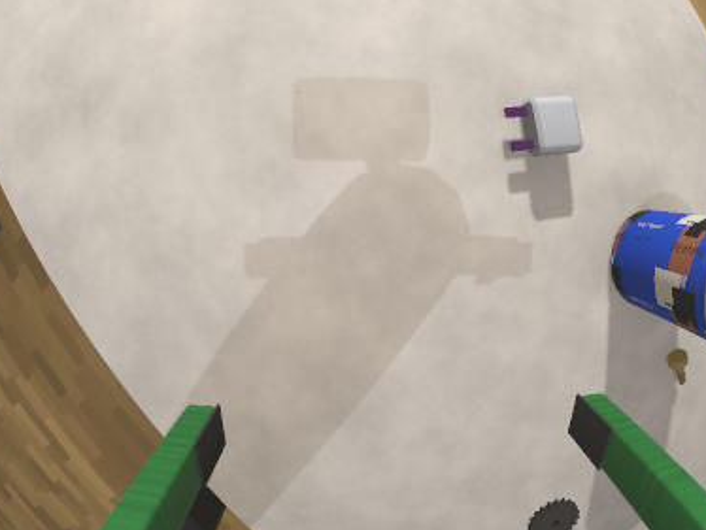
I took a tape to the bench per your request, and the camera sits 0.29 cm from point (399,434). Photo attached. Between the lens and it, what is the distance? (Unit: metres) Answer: 0.29 cm can't be right. It looks like about 0.291 m.
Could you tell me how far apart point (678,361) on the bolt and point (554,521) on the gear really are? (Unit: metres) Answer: The distance is about 0.18 m.
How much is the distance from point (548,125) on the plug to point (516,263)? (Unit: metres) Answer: 0.095 m
